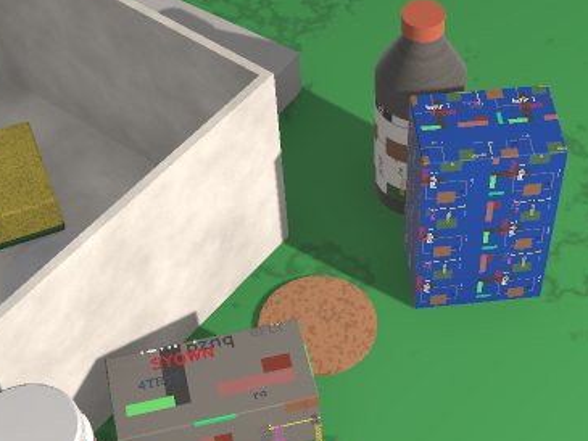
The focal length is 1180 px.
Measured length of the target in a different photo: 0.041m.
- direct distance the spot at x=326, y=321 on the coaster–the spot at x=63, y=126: 0.296m
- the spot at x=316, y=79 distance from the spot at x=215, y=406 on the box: 0.379m
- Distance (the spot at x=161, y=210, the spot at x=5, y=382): 0.142m
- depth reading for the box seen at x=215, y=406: 0.741m
